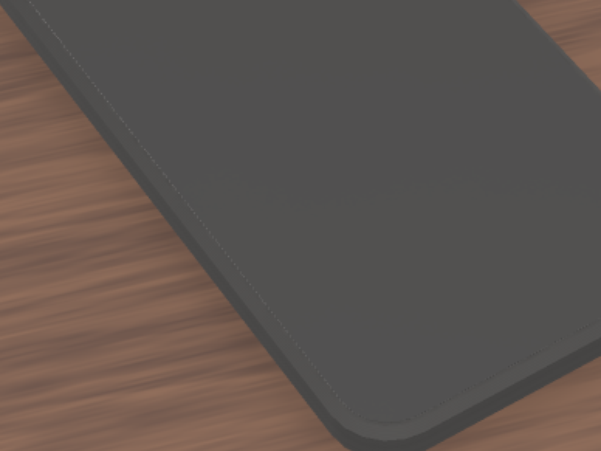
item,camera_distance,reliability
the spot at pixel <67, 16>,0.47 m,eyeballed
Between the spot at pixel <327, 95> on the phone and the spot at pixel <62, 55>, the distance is 0.04 m.
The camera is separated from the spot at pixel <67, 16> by 0.46 m.
